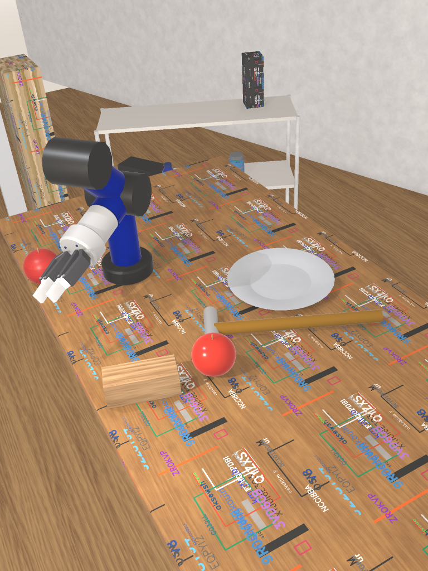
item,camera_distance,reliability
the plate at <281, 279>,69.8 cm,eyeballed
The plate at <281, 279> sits 130.1 cm from the camera.
